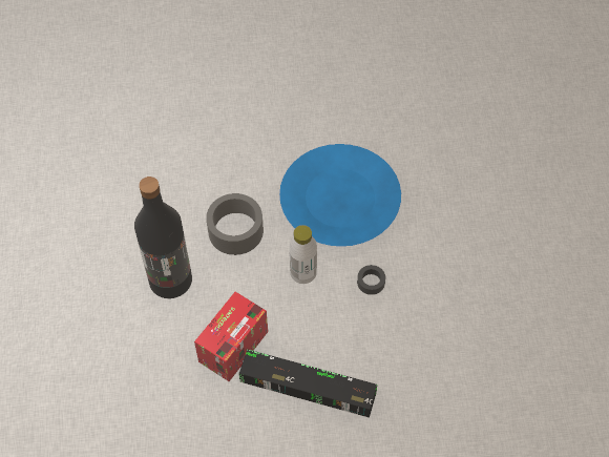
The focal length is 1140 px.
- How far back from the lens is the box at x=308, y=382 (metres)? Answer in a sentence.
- It's roughly 1.84 m from the lens.
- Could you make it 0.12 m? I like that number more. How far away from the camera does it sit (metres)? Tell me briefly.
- Maybe 1.84 m.
